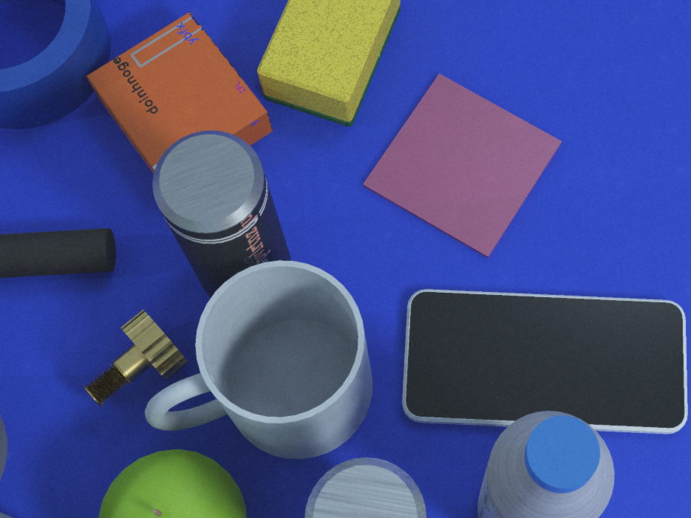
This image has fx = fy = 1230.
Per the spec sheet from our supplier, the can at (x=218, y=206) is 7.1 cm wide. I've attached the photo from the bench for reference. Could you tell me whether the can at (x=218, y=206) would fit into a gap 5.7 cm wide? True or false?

false

